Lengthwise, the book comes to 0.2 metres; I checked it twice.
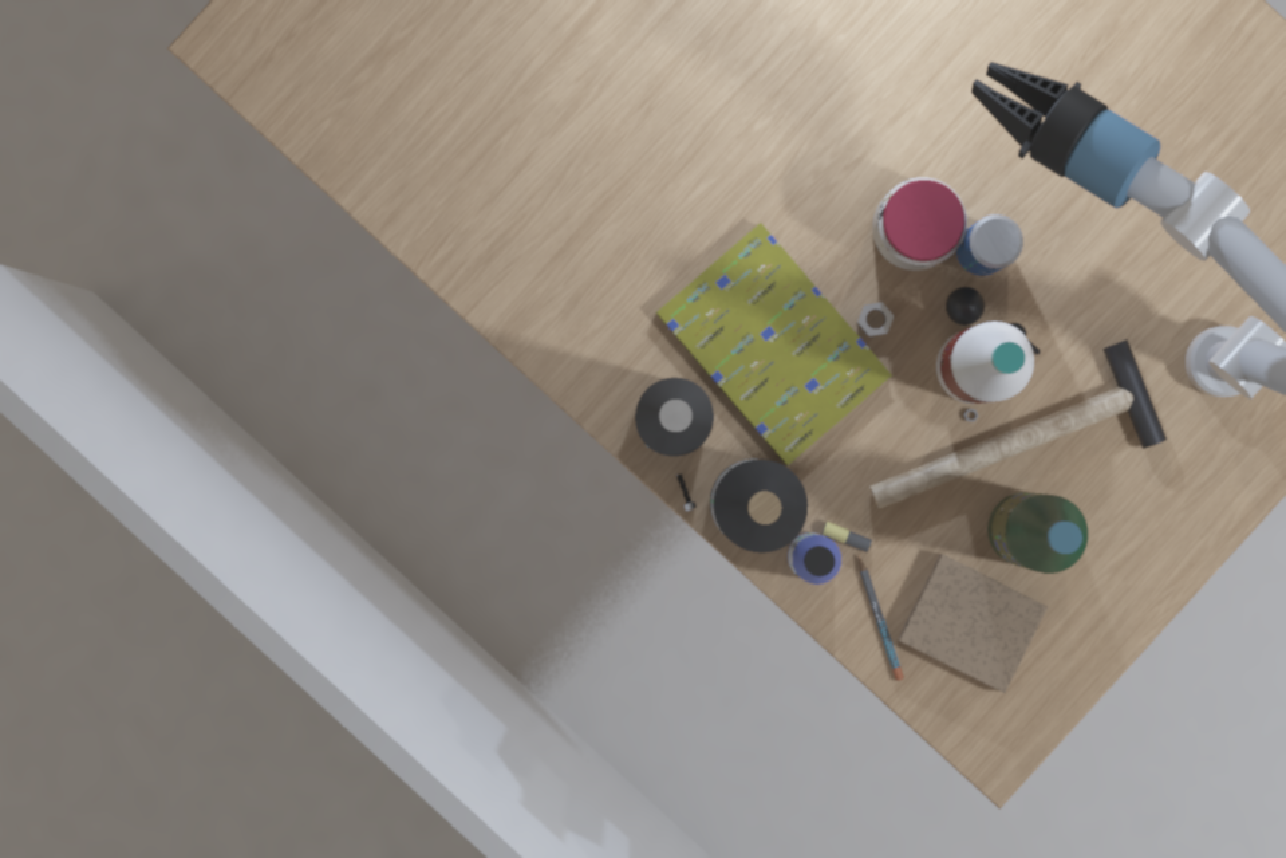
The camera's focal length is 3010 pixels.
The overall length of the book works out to 0.2 metres.
